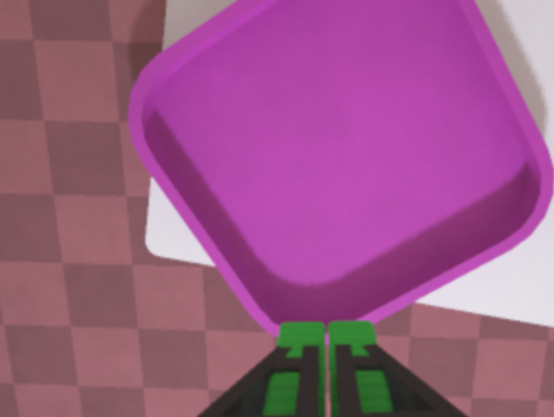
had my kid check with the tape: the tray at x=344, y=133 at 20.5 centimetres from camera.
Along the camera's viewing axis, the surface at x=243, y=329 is 24.3 centimetres out.
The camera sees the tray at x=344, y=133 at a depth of 20.5 centimetres.
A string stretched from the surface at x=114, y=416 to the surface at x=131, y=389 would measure 2.2 centimetres.
